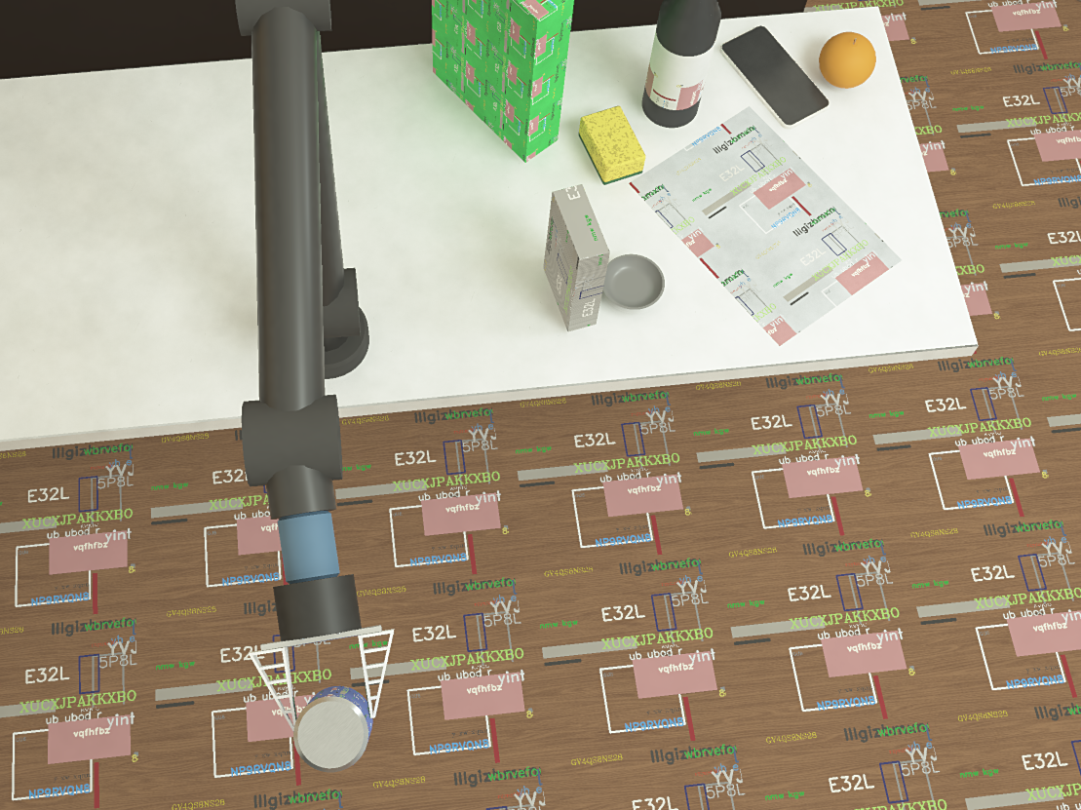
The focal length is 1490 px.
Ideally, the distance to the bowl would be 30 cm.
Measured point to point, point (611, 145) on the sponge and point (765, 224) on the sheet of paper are 22 cm apart.
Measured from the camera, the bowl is 188 cm away.
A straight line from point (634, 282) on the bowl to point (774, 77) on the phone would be 38 cm long.
